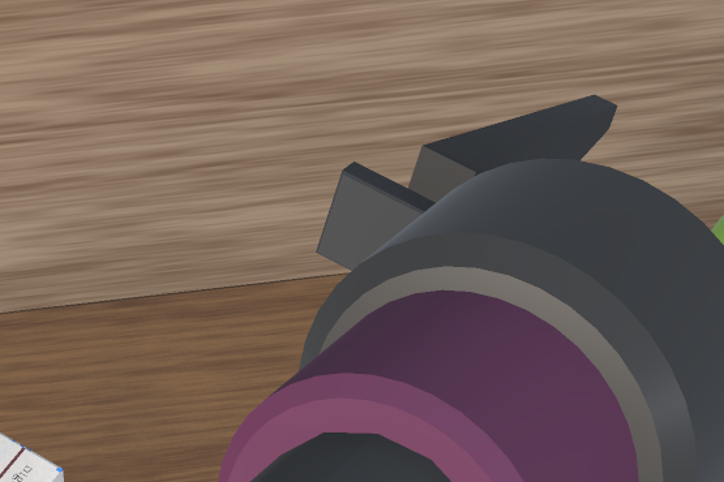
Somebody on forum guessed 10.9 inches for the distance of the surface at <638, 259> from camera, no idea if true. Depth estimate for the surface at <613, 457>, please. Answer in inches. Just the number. 20.9
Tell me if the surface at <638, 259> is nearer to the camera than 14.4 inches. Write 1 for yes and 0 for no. 0
